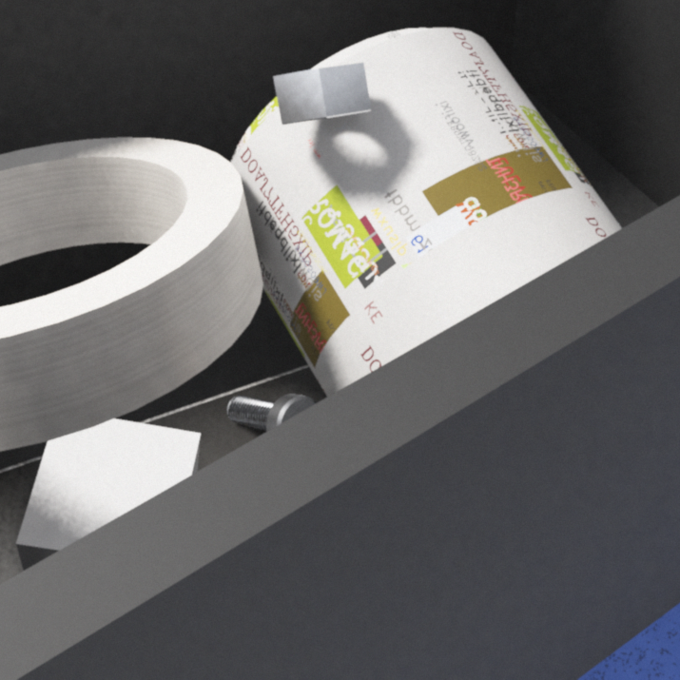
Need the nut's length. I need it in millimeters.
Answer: 19 millimeters.
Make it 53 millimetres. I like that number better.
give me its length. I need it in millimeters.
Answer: 19 millimeters.
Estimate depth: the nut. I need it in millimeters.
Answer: 222 millimeters.
